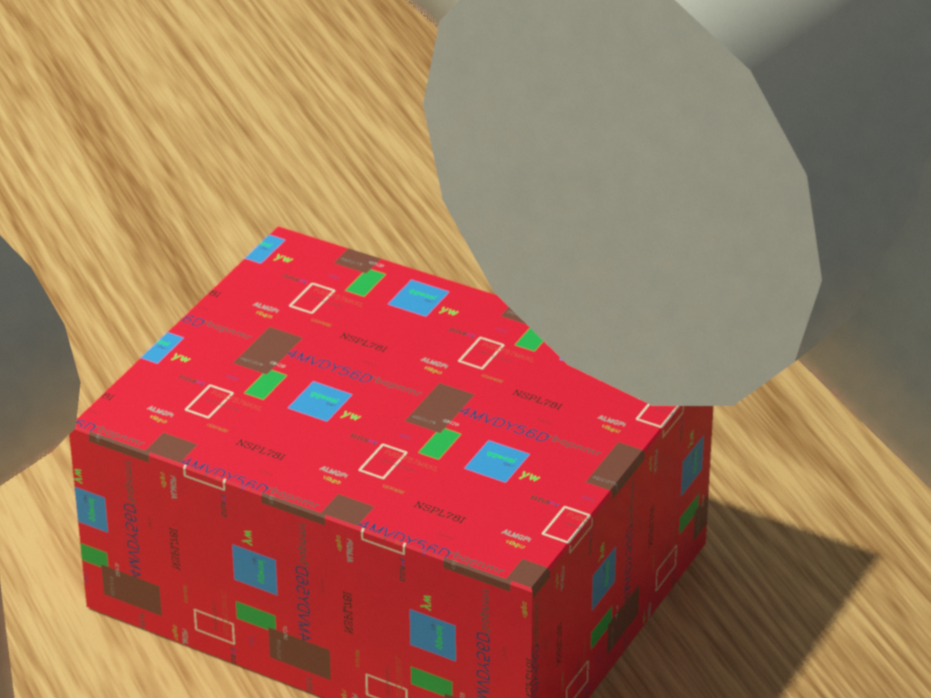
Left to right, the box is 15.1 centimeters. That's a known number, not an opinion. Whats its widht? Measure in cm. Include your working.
True span = 15.1 cm (your figure)
There's nothing to calculate: the width is 15.1 cm.
